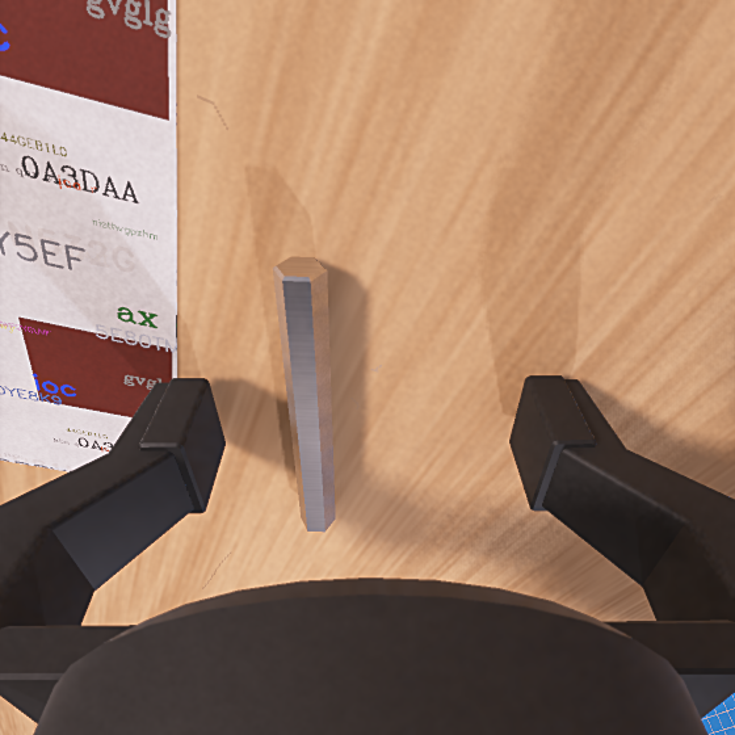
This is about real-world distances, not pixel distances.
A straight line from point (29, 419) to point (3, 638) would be 7 centimetres long.
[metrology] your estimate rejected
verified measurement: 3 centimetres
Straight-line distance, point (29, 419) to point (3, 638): 3 centimetres.
